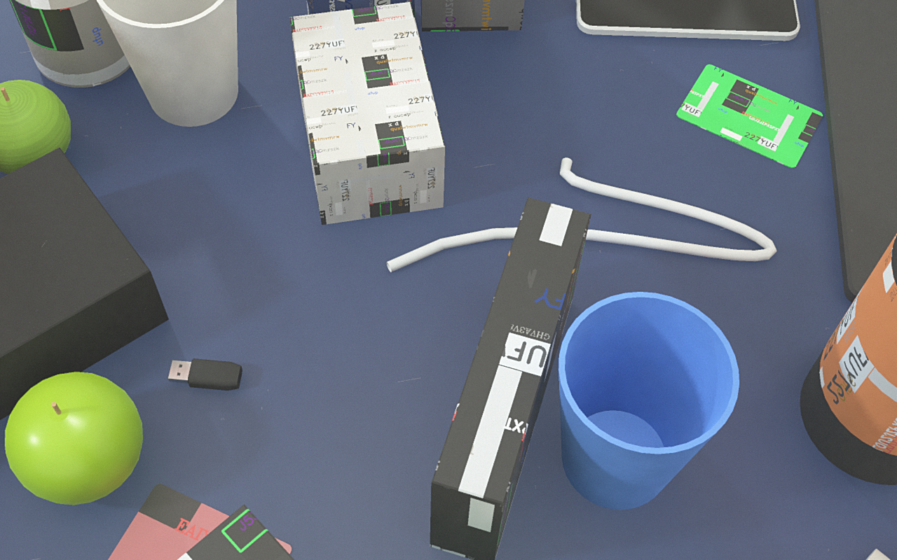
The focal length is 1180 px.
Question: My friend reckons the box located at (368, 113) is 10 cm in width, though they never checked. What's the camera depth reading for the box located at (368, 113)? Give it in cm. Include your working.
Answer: Physical span: about 7.9 cm
Edges: (305, 121), (434, 101)
Span in pixels = sqrt((434 - 305)^2 + (121 - 101)^2) = 131 px
Depth = focal length * physical span / span in pixels = 1180 * 7.9 / 131 = 71.2 cm
